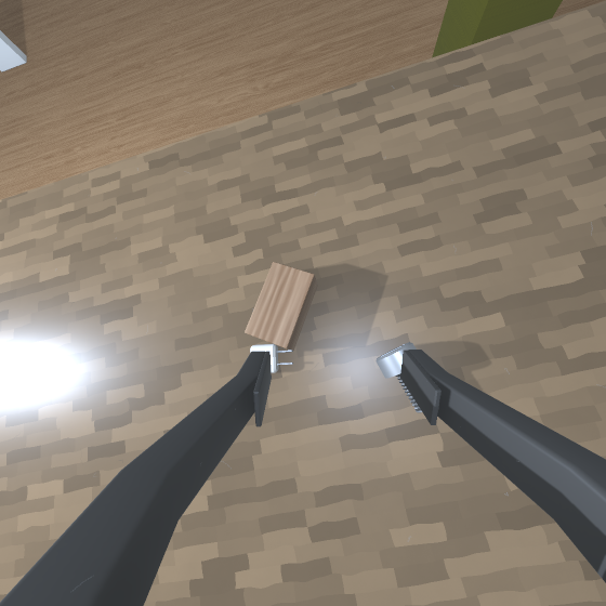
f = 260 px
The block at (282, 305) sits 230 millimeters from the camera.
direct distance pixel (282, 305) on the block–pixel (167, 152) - 267 millimeters
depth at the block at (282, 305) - 230 millimeters
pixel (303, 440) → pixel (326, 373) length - 62 millimeters
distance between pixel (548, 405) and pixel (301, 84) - 1689 millimeters
